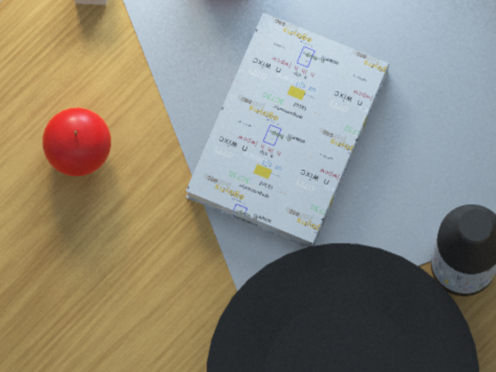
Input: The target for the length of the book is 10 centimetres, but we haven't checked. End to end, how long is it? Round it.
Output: about 20 centimetres
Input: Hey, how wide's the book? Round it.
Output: about 13 centimetres
